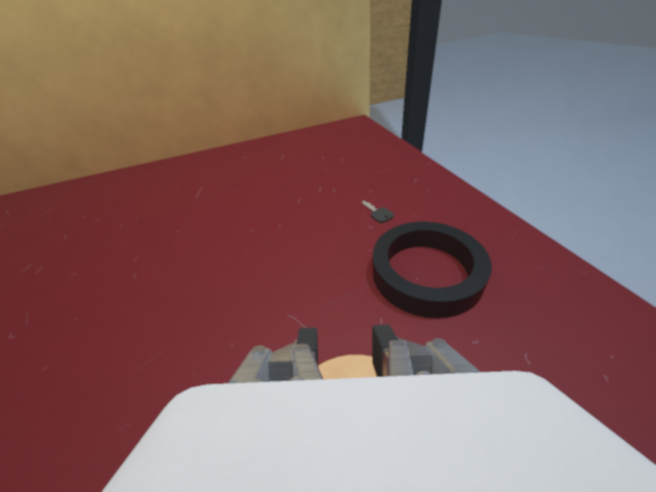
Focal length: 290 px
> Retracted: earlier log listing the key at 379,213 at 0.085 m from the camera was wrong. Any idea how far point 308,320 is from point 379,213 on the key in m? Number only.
0.167
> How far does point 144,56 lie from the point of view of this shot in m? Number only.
0.458
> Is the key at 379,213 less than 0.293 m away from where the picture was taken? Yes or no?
no
